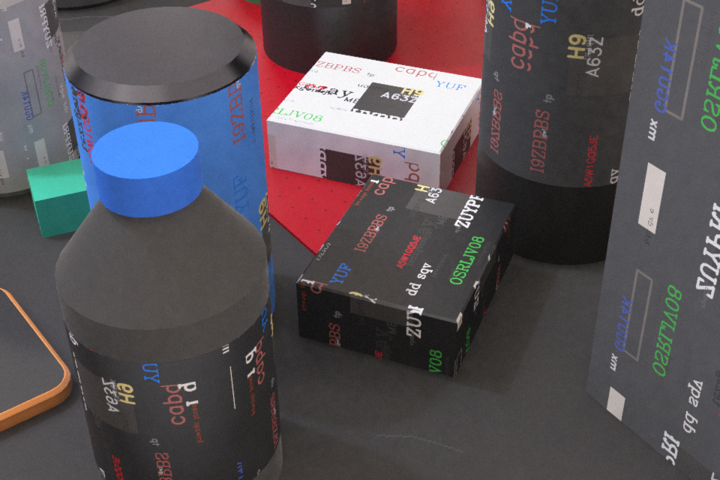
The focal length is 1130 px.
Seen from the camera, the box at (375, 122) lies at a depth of 52 centimeters.
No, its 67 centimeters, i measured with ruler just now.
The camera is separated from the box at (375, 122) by 67 centimeters.
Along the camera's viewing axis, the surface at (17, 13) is 61 centimeters out.
